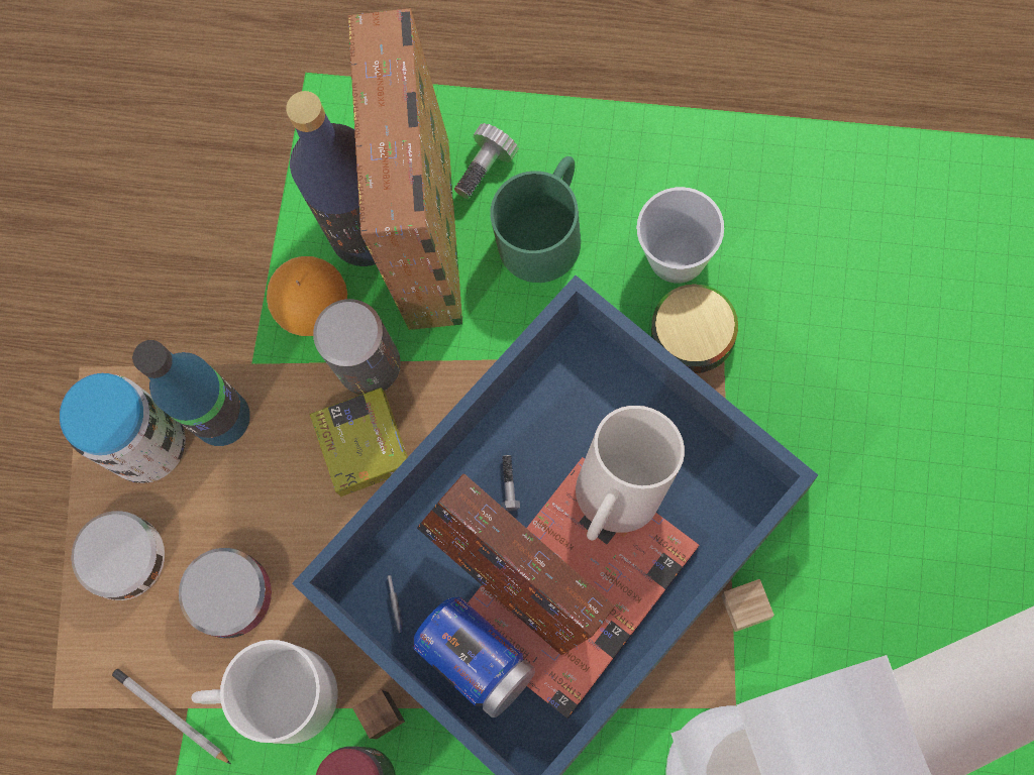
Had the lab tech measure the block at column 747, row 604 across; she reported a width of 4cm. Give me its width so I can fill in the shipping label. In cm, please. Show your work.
Actual span ≈ 4.0 cm (given)
Answer: 4.0 cm
